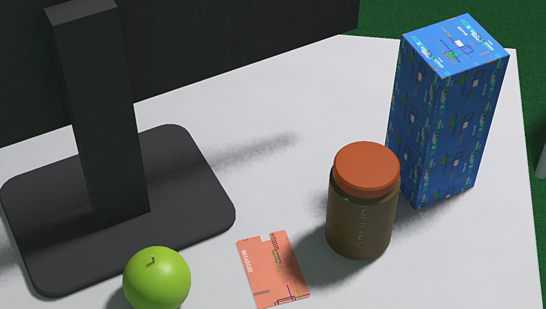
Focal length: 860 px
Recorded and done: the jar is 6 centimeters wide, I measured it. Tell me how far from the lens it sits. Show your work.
Physical size ≈ 6.0 cm, as given
Edges: (328, 195), (396, 206)
Size in the image = √((396 - 328)² + (206 - 195)²) = 69 px
Depth = focal length · physical size / size in the image = 860 · 6.0 / 69 = 74.8 cm
